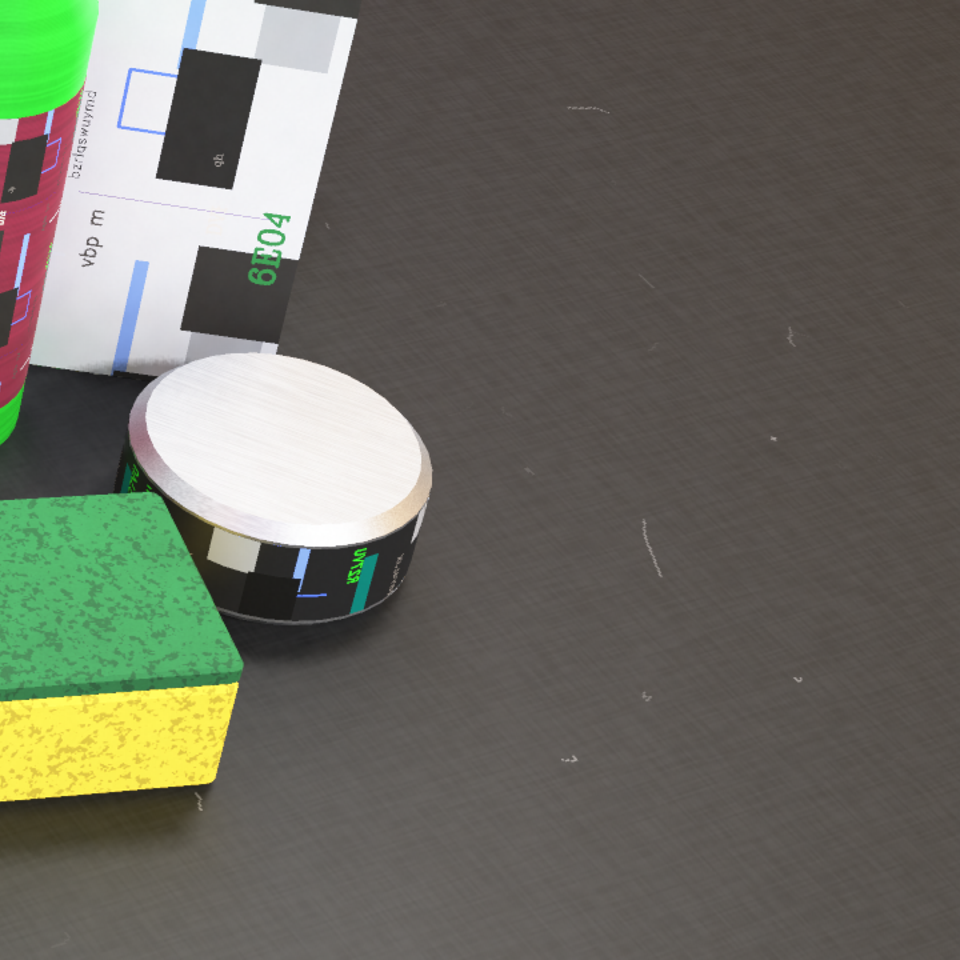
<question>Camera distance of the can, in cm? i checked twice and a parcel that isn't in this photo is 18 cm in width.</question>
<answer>111.6</answer>
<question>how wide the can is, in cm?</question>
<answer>8.3</answer>
